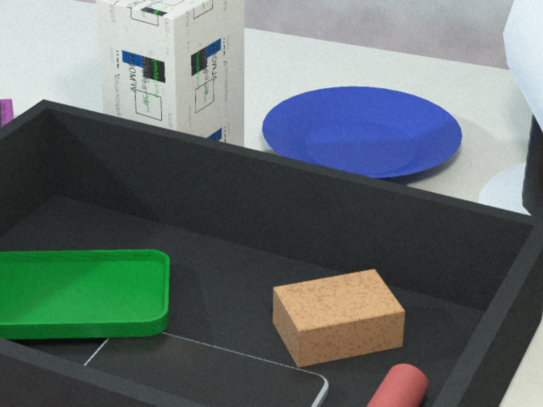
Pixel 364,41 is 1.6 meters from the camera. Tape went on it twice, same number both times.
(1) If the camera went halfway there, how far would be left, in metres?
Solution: 0.8
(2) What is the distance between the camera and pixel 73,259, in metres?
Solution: 1.058
